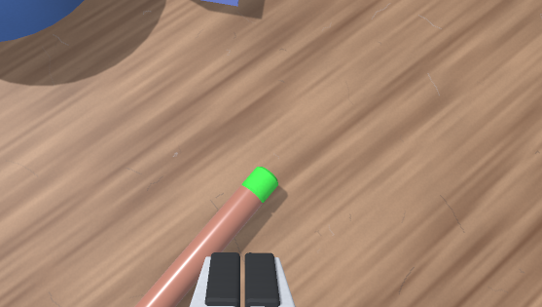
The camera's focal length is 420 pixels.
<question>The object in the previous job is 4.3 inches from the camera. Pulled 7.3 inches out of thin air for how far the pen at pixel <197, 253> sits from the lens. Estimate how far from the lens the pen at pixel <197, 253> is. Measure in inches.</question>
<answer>5.6 inches</answer>
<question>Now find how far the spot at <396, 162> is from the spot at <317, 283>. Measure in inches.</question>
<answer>2.3 inches</answer>
